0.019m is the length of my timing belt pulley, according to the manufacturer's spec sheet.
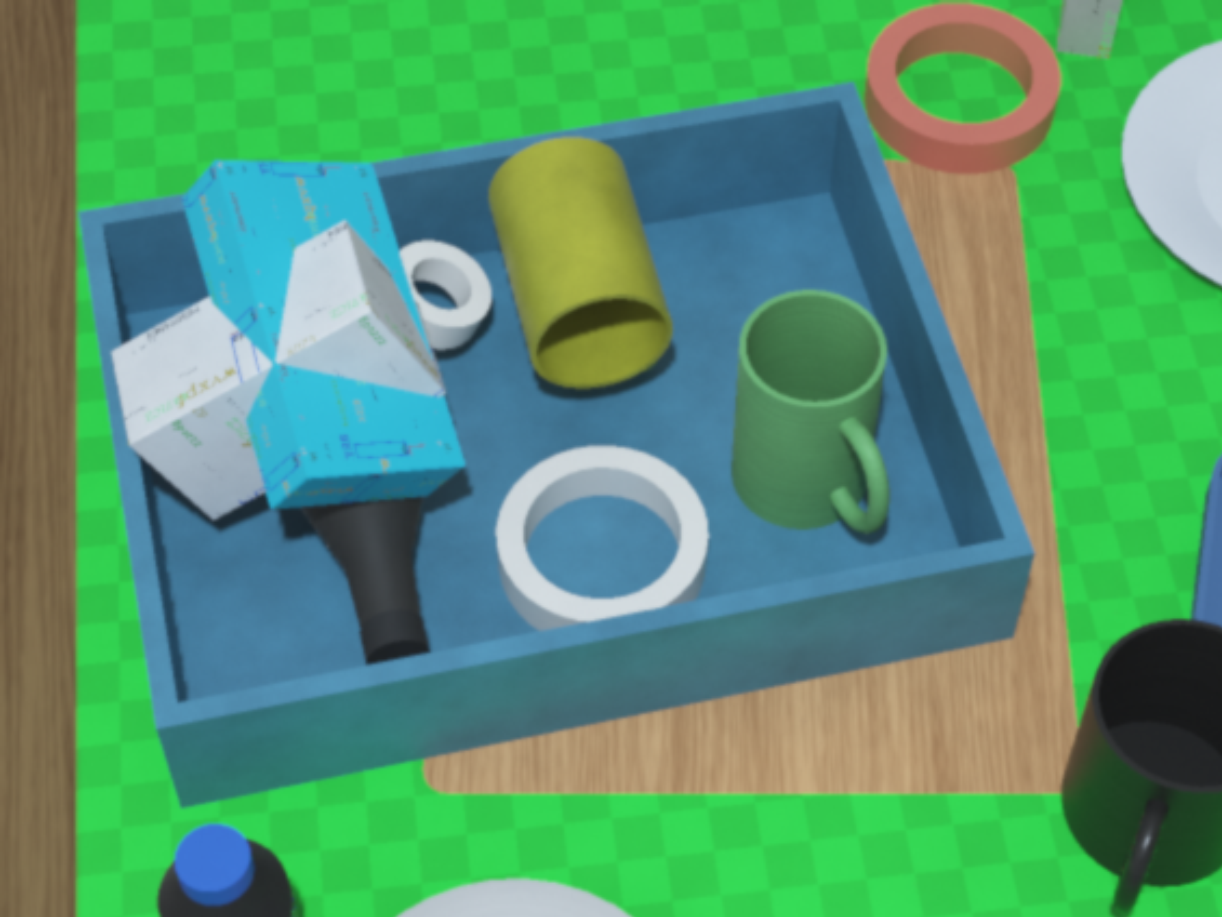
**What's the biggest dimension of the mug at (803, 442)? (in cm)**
Approximately 11.9cm

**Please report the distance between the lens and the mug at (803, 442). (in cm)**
Approximately 117.8cm

